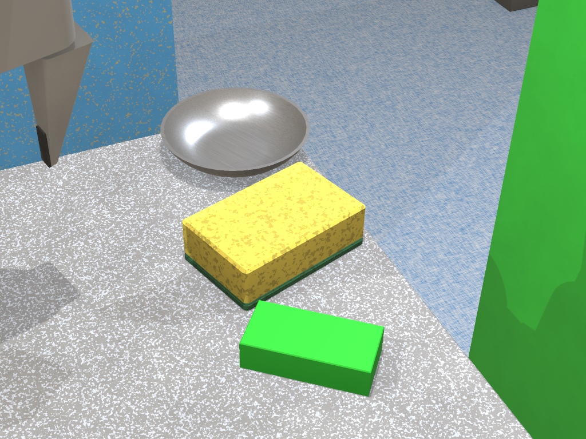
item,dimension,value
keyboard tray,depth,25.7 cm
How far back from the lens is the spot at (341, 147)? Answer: Approximately 230.5 cm
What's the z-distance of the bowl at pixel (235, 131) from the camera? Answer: Approximately 81.8 cm
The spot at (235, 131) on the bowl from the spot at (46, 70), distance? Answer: Approximately 32.9 cm
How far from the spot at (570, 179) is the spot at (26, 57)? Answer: Approximately 63.8 cm
